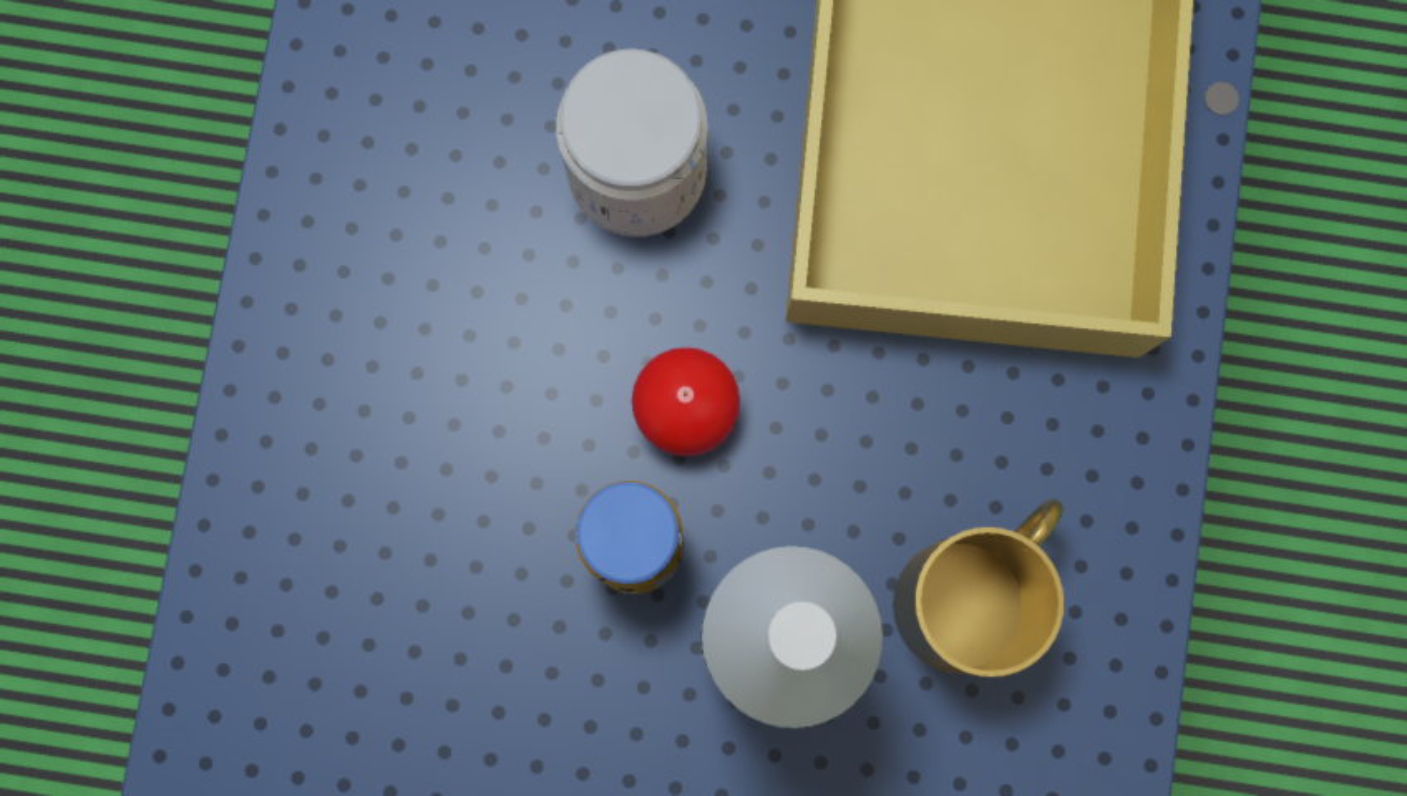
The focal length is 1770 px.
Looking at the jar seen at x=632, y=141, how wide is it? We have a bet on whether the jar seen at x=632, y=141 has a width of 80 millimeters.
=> 85 millimeters.
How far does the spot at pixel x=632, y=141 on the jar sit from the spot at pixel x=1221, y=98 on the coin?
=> 399 millimeters.
